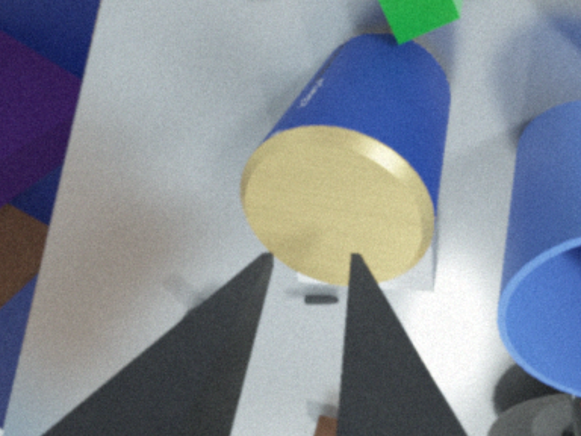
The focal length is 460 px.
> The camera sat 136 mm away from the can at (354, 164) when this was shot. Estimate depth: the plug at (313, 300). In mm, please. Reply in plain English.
The plug at (313, 300) has a depth from the camera of 339 mm.
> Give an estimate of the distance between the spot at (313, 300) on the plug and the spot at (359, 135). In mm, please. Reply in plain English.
Straight-line distance, the spot at (313, 300) on the plug to the spot at (359, 135): 222 mm.
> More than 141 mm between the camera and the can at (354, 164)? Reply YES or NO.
NO
